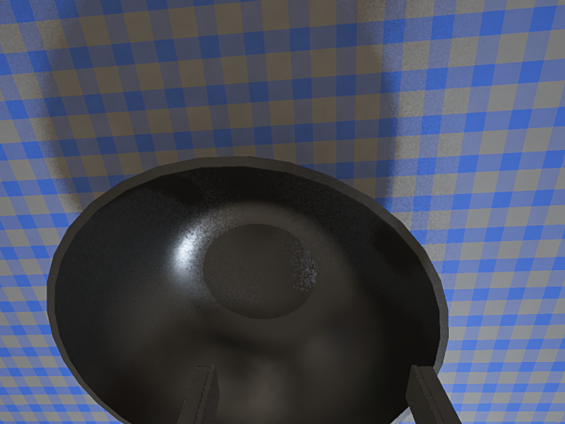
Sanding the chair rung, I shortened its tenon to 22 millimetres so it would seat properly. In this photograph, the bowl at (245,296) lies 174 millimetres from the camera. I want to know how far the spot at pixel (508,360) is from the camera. About 189 millimetres.
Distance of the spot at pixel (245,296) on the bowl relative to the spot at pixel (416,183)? About 108 millimetres.
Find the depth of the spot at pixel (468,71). About 128 millimetres.
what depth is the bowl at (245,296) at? 174 millimetres.
